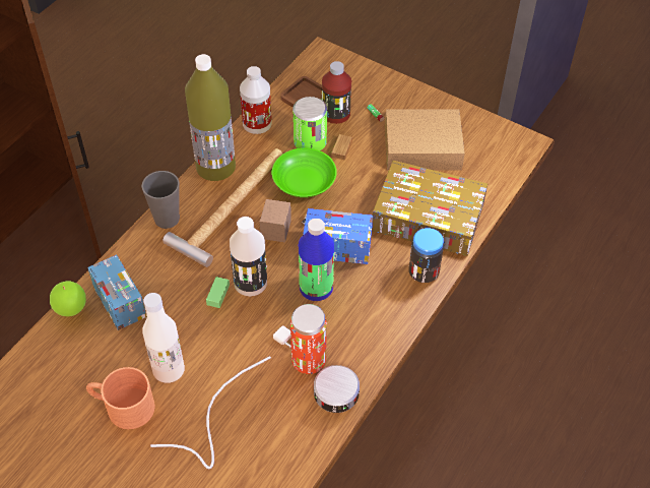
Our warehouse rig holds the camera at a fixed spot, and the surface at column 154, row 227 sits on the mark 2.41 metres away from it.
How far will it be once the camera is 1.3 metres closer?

1.11 metres.

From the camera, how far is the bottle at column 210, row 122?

2.34 metres.

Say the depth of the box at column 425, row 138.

2.51 metres.

